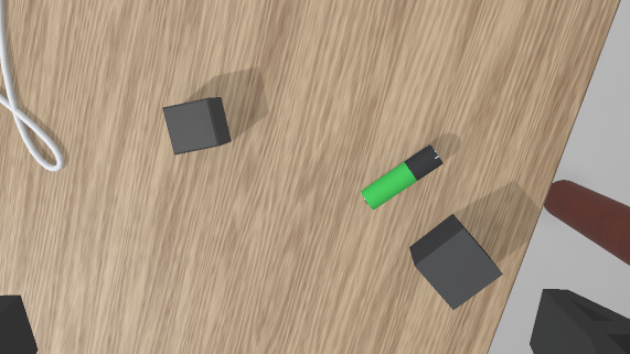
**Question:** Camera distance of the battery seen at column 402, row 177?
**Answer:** 15 in.

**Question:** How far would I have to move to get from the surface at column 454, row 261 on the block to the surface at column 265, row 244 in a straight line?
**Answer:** 6.1 in.

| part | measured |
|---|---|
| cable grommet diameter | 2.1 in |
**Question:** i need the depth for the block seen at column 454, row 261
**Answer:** 14.2 in.

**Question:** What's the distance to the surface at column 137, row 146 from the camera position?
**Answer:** 16.4 in.

